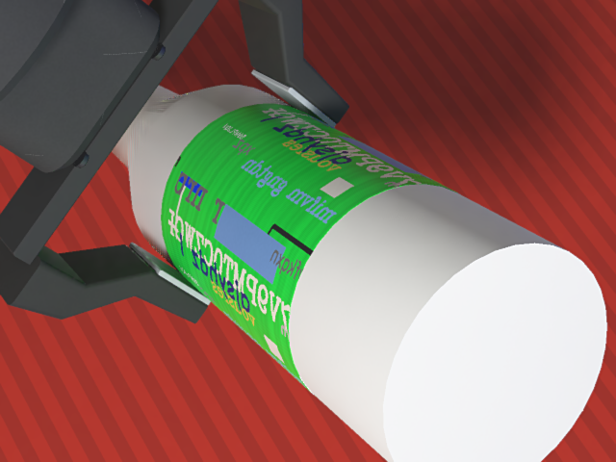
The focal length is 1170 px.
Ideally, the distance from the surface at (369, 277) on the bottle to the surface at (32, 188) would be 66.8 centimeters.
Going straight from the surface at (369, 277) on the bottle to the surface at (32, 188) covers 10.9 centimeters.
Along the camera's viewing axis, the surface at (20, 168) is 50.1 centimeters out.
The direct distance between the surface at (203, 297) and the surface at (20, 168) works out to 19.8 centimeters.
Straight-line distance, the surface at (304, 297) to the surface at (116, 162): 25.6 centimeters.
